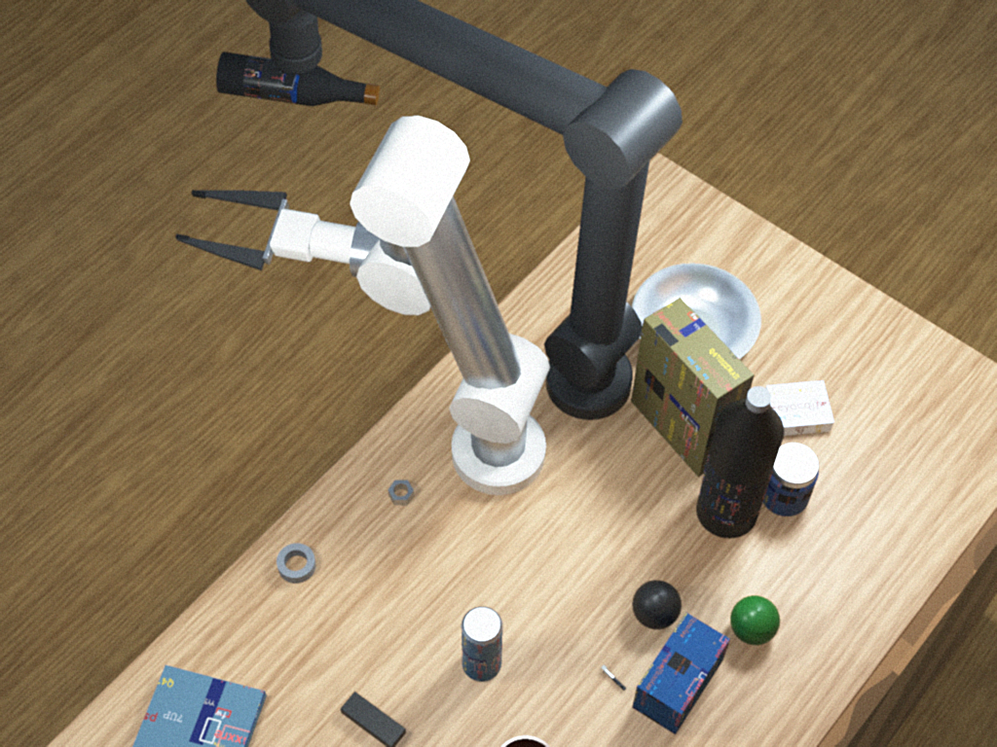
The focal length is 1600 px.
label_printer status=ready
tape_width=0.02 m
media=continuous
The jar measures 0.06 m across.
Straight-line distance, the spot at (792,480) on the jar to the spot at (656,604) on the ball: 0.26 m.
